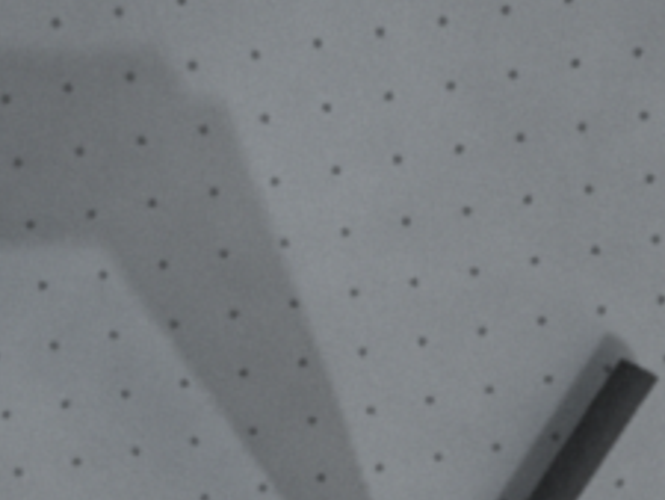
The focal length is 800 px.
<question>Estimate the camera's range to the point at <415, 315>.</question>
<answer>Roughly 0.136 m from the viewpoint.</answer>
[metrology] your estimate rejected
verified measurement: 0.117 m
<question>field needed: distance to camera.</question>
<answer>The camera is 0.117 m from the point at <415, 315>.</answer>
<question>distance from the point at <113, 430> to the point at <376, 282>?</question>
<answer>I get 0.042 m.</answer>
